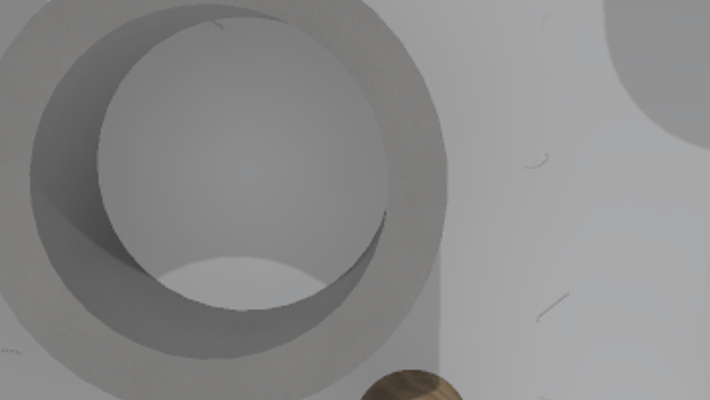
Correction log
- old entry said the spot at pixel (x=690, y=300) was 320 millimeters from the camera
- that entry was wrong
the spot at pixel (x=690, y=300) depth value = 272 millimeters.
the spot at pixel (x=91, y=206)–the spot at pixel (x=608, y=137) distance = 132 millimeters.
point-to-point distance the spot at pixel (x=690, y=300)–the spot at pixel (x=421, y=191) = 92 millimeters.
